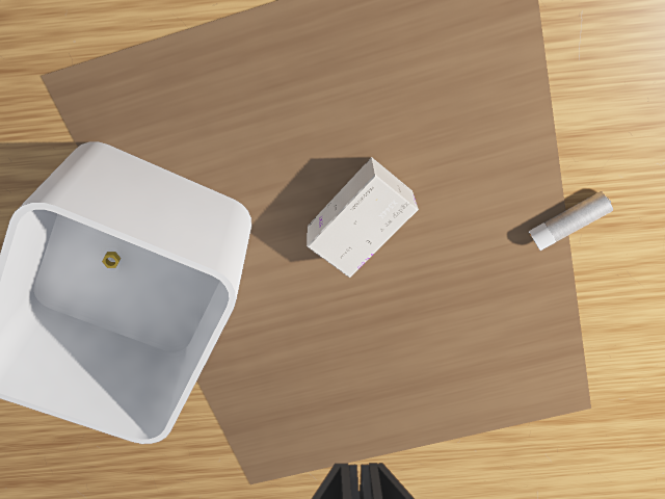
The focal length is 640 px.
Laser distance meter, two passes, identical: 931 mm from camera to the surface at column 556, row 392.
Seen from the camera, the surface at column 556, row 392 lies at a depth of 931 mm.
